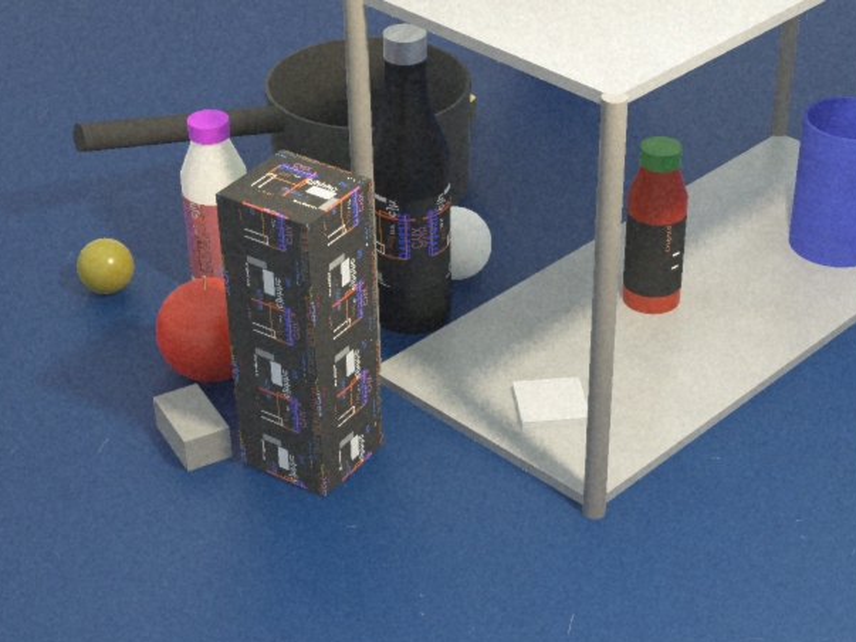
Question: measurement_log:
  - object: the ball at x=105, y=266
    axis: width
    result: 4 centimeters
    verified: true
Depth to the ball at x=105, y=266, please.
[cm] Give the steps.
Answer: True size ~ 4.0 cm (from the question)
Endpoints: (77, 266), (132, 266)
Size in the image = 132 - 77 = 55 px
Focal length ~ 1740 px
Depth = focal length * true size / size in the image = 1740 * 4.0 / 55 = 126.5 cm
